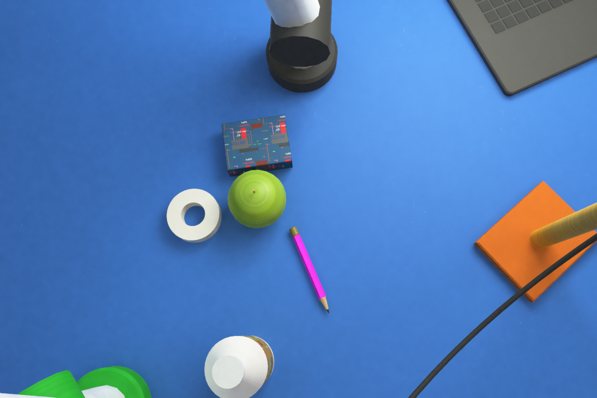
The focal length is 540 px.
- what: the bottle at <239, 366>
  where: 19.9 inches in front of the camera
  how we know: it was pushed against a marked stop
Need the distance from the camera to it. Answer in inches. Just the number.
19.9
